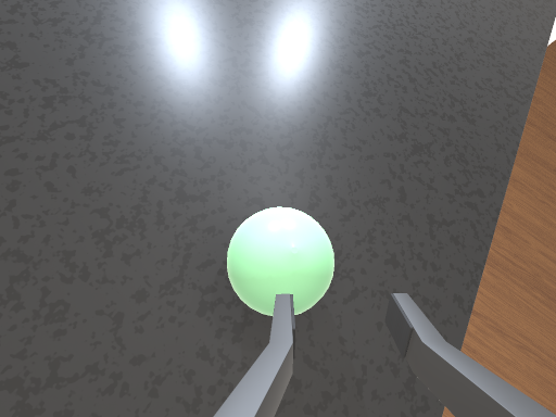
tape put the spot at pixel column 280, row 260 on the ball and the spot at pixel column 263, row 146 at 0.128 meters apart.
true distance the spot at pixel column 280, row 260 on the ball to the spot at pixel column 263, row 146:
0.128 meters
